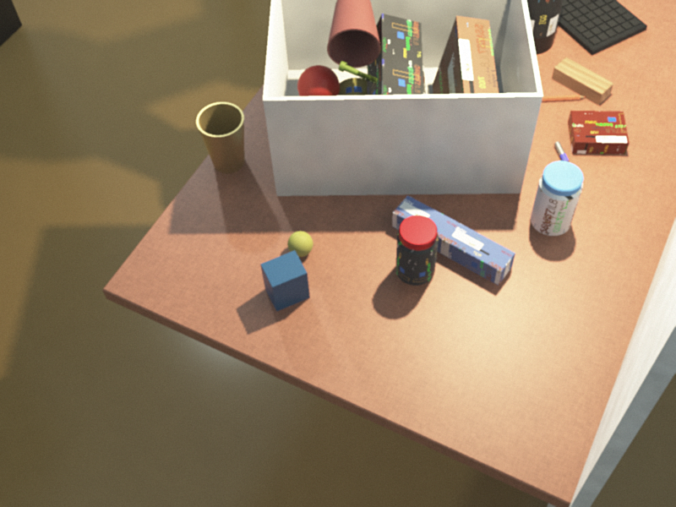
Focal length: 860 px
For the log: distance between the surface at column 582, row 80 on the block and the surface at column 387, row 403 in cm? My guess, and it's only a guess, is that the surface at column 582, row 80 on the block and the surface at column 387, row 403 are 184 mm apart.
69.7 cm.

